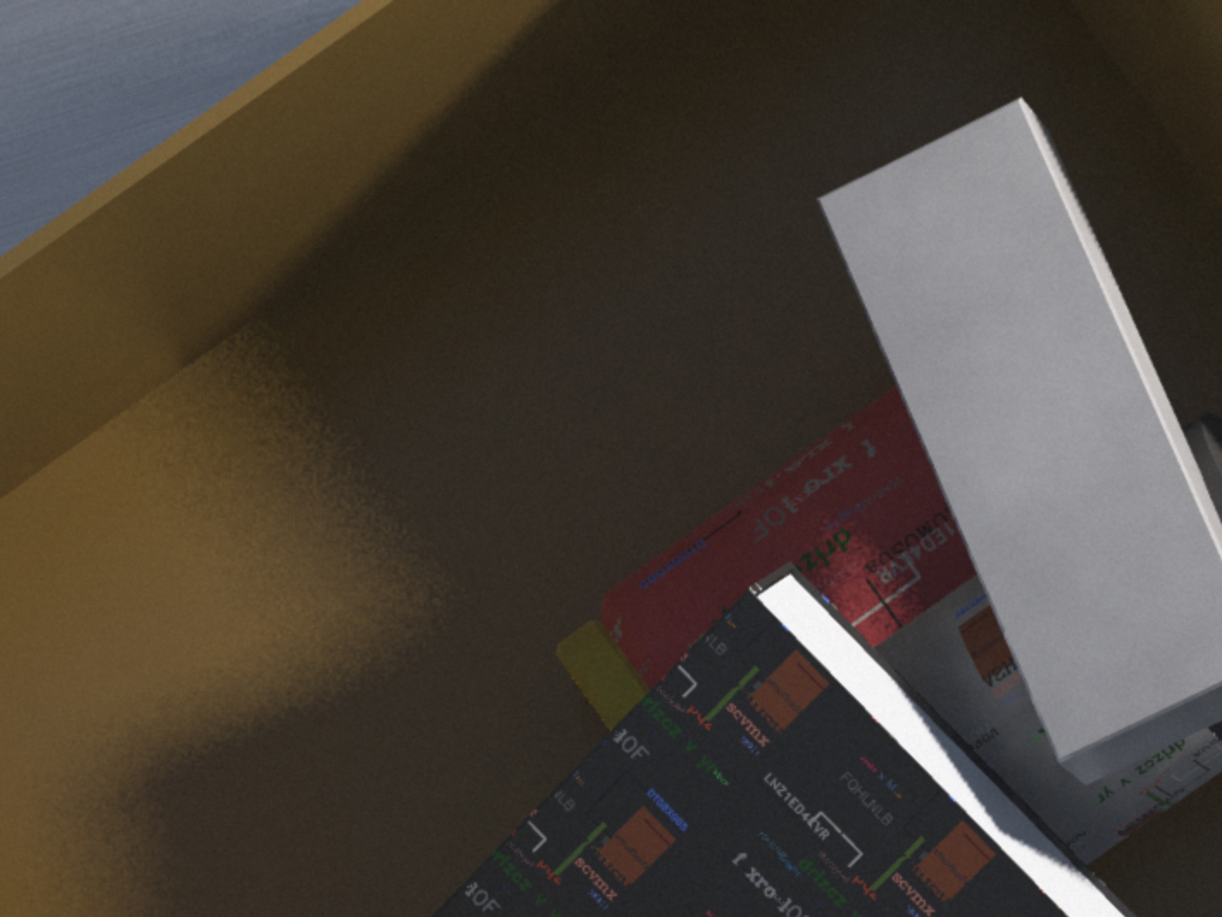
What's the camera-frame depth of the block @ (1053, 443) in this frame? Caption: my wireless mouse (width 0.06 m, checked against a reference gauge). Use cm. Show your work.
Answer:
Real size ≈ 5.9 cm
Edge pixels: (941, 491), (1163, 392)
Size in the image = sqrt((1163 - 941)^2 + (491 - 392)^2) = 243 px
Focal length ≈ 5880 px
Depth = focal length * real size / size in the image = 5880 * 5.9 / 243 = 142.8 cm
